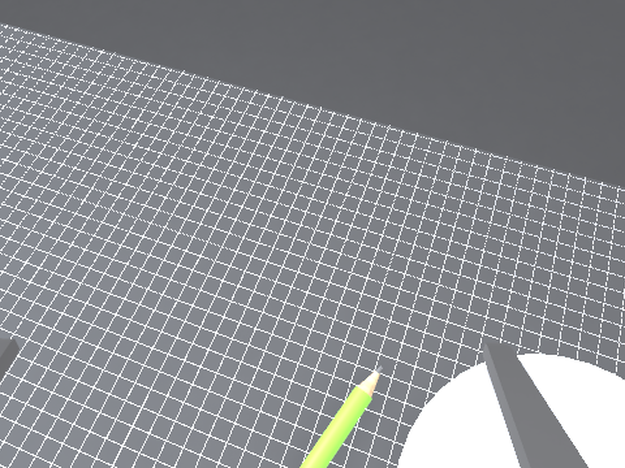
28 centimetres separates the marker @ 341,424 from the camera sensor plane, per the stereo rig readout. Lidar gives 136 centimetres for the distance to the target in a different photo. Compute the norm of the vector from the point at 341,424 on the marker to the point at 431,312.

~9 centimetres

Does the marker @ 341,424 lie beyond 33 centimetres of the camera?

no

